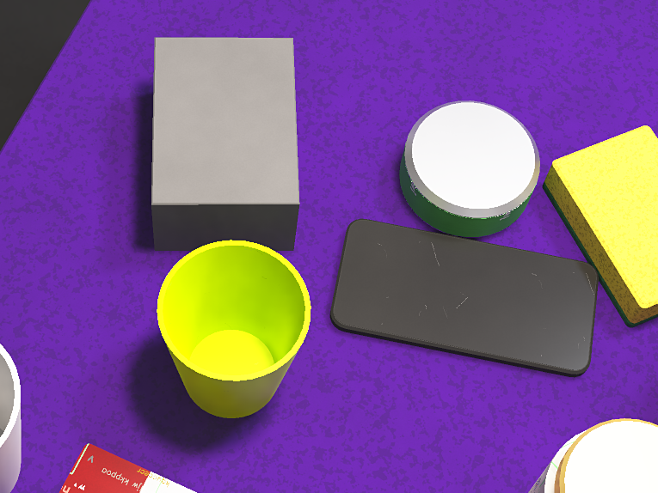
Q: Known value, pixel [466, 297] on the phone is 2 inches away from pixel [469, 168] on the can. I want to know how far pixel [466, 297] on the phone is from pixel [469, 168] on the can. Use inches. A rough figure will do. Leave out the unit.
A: 2
